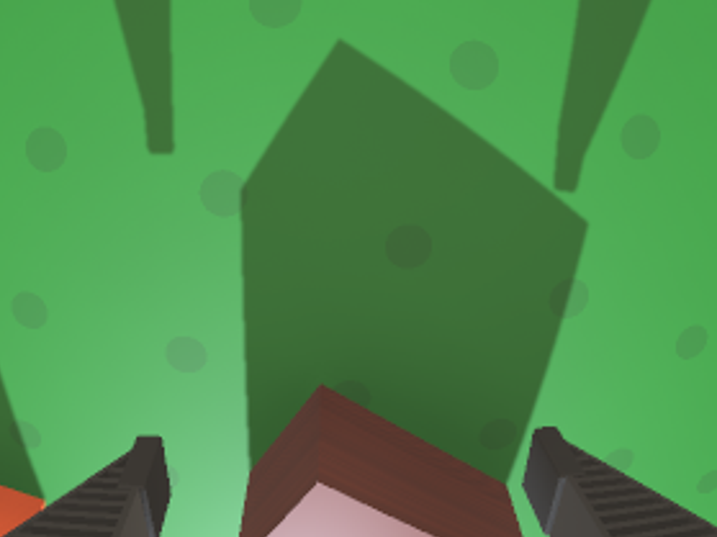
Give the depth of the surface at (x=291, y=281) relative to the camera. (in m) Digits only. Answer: 0.155
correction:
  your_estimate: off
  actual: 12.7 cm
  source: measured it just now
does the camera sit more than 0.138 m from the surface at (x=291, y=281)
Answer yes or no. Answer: no
